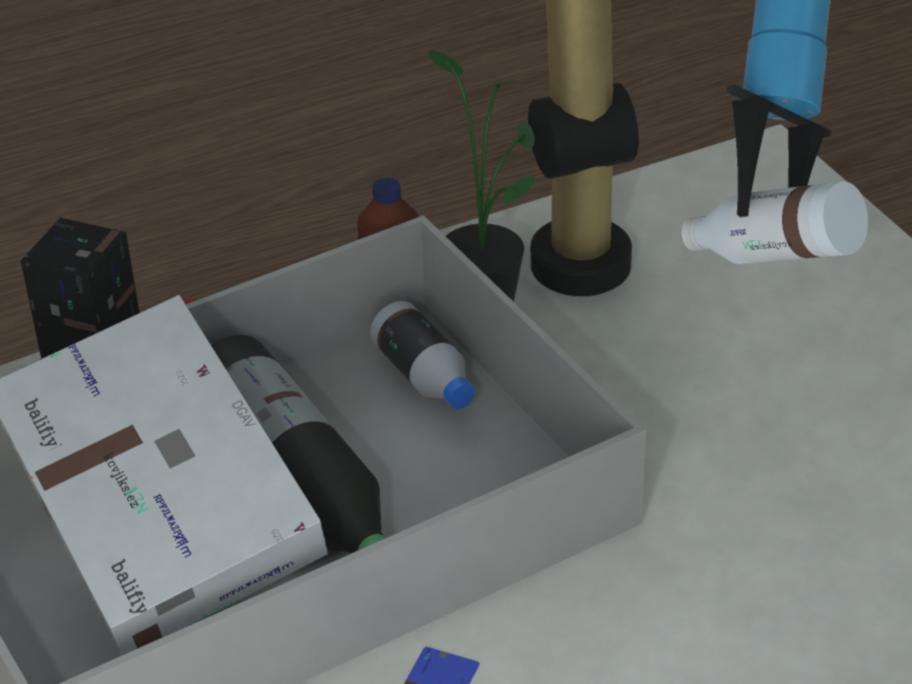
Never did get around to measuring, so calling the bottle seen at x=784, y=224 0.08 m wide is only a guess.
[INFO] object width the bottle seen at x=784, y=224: 0.06 m
